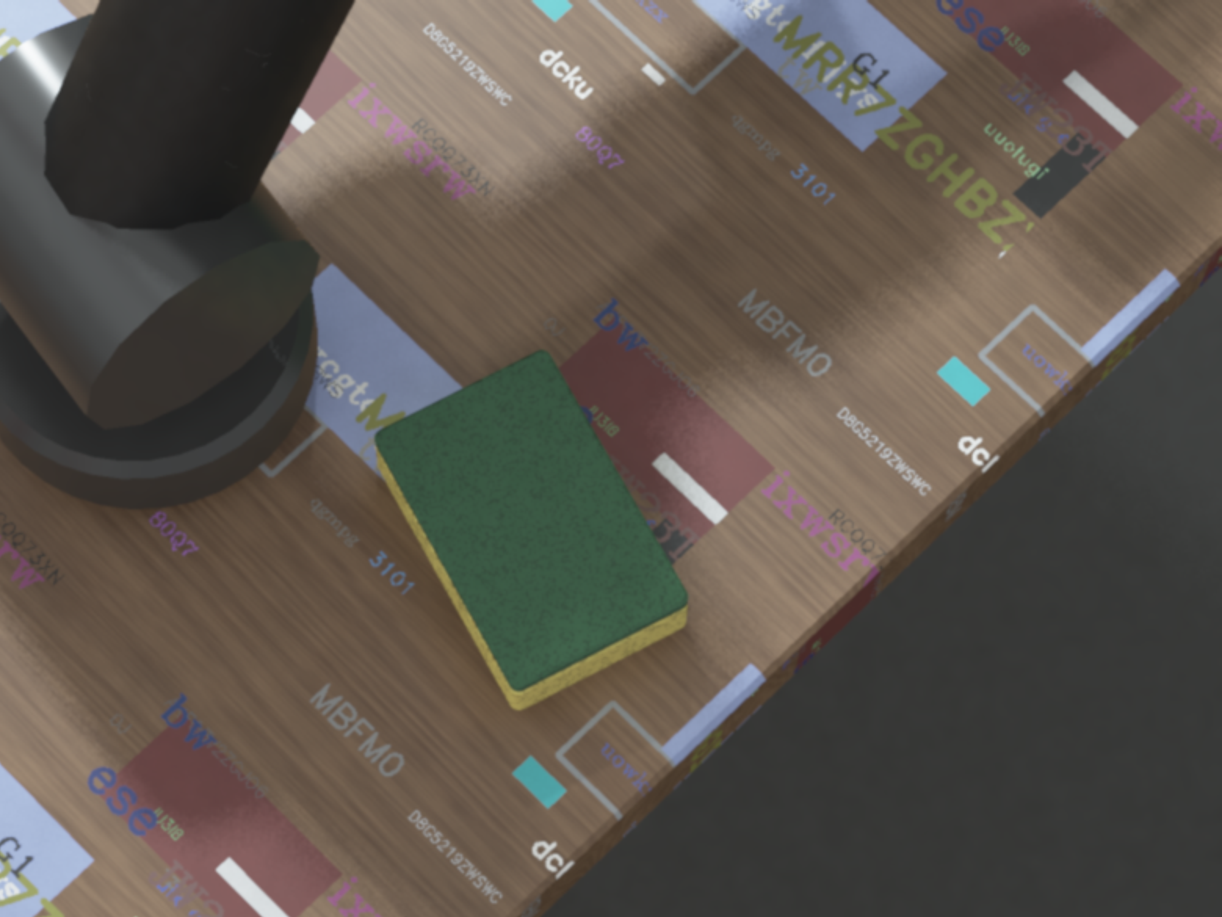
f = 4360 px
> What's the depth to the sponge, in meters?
Roughly 1.28 m.
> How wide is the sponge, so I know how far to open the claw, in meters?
Something like 0.06 m.
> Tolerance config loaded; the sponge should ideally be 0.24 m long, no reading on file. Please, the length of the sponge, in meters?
Around 0.09 m long.
